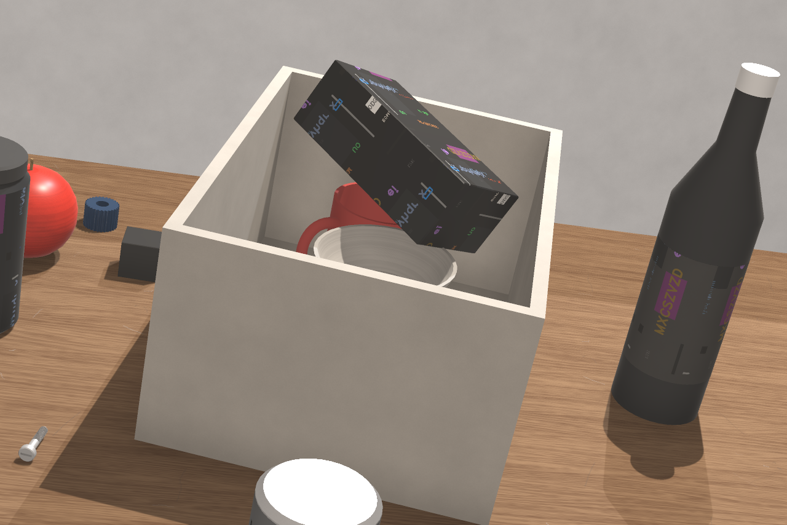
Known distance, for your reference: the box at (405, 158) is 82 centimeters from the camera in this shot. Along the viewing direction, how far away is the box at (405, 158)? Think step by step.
Distance from the camera = 82.0 cm (your figure)
There's nothing to calculate: the depth is 82.0 cm.
